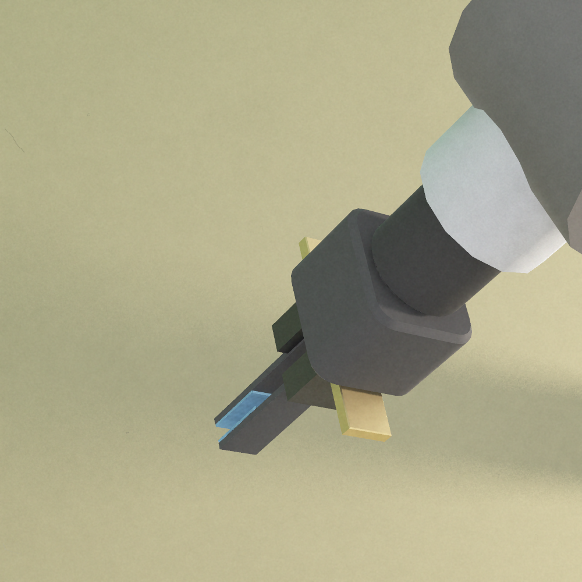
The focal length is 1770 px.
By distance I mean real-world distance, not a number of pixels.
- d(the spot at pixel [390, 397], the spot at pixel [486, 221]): 52.9 centimetres.
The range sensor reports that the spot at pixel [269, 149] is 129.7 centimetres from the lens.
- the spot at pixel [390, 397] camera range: 117.2 centimetres.
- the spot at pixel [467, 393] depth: 117.4 centimetres.
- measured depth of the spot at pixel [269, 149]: 129.7 centimetres.
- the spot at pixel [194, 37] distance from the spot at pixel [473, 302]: 32 centimetres.
